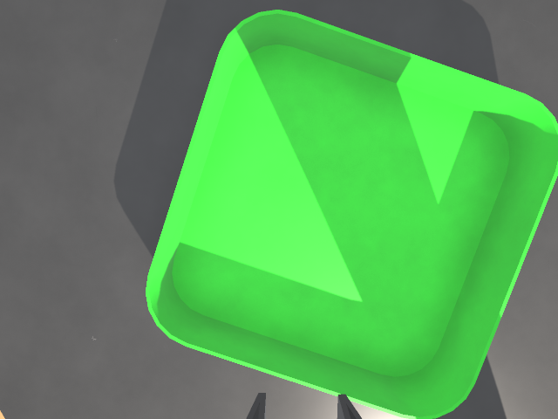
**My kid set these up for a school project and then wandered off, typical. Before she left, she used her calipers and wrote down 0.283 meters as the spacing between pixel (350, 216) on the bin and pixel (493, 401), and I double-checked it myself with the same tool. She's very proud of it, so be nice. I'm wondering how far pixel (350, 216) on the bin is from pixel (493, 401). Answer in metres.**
0.283 meters.

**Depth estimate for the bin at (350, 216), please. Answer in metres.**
0.421 meters.

